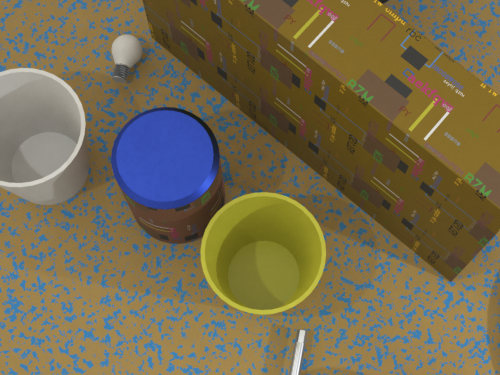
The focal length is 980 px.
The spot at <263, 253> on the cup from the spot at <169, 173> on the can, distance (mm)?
128
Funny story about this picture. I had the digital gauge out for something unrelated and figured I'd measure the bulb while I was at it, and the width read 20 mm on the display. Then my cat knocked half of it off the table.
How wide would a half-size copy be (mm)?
10
